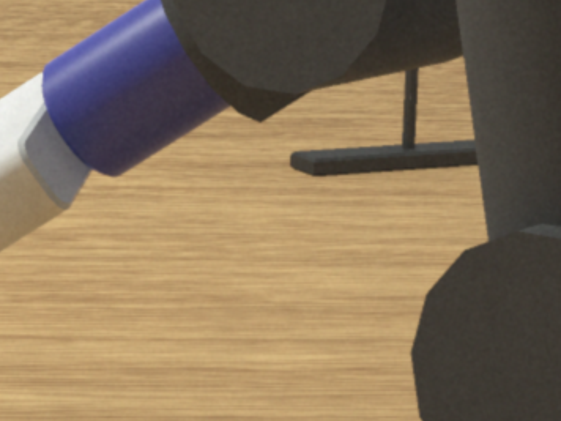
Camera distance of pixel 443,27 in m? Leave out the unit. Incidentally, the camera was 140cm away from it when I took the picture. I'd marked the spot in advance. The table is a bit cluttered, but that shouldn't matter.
1.4

